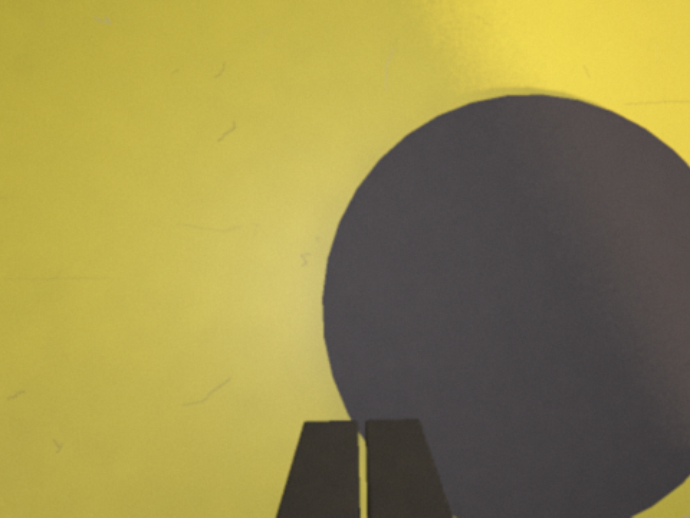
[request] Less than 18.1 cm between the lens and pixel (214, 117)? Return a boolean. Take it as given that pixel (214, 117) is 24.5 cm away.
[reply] False
